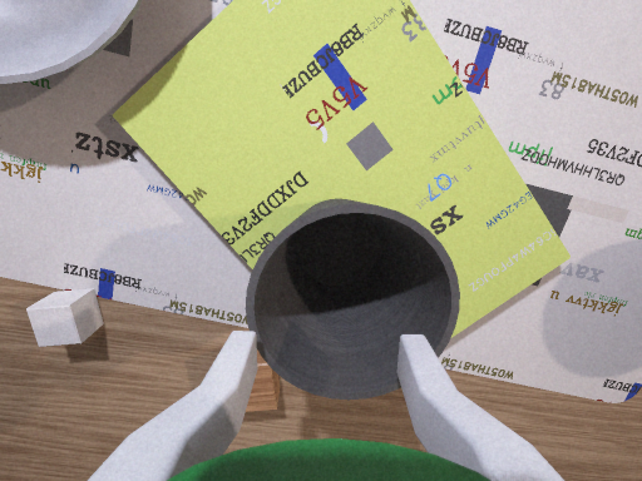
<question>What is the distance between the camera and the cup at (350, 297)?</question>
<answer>About 19.6 centimetres</answer>
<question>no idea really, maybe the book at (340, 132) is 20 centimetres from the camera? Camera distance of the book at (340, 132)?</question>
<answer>About 18.9 centimetres</answer>
